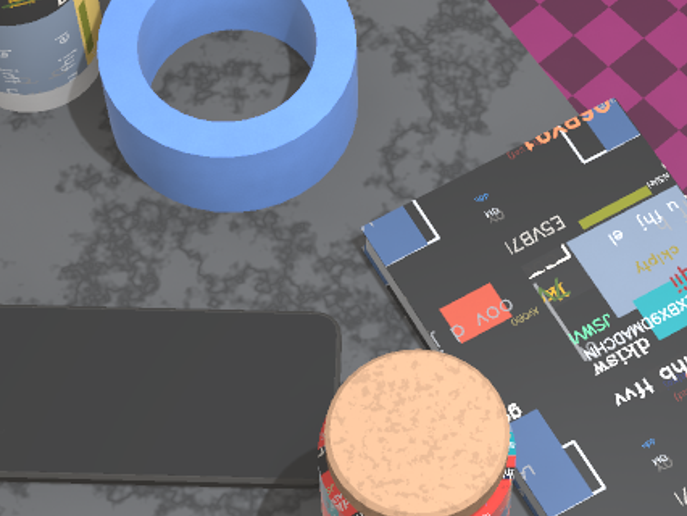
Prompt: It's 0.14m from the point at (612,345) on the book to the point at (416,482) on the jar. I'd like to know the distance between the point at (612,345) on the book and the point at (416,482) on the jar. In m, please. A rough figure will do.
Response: 0.14m

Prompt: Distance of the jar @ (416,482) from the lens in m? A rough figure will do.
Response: 0.78m

